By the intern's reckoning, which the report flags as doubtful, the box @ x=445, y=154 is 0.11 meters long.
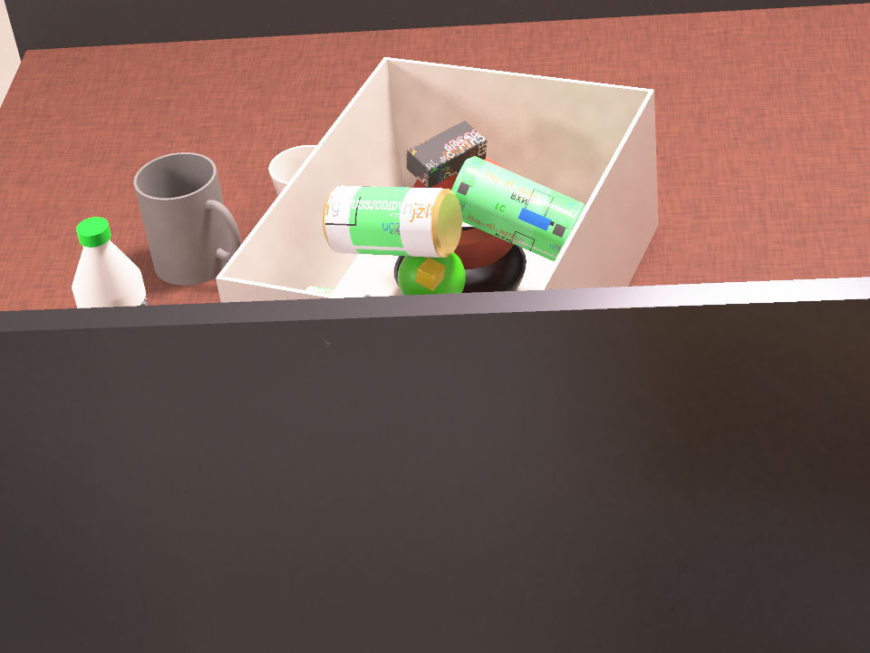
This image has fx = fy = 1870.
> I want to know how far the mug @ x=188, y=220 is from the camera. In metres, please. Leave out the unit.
1.95
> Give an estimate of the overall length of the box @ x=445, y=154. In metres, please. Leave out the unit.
0.08
